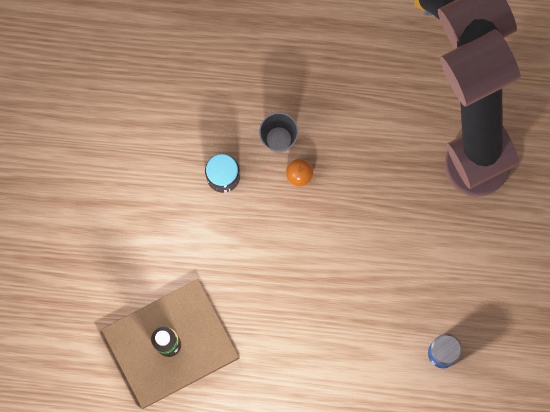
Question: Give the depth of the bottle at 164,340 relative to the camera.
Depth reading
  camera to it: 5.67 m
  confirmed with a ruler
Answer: 5.67 m from the camera.

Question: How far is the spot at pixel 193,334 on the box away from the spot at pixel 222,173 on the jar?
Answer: Straight line: 0.43 m.

